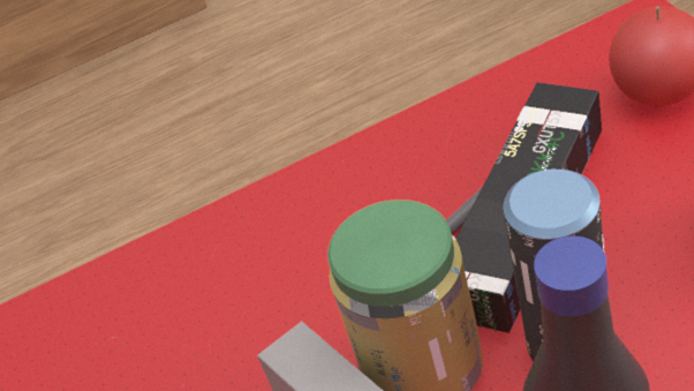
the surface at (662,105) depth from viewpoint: 88 centimeters.
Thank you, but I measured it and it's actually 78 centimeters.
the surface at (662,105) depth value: 78 centimeters.
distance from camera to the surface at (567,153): 73.1 centimeters.
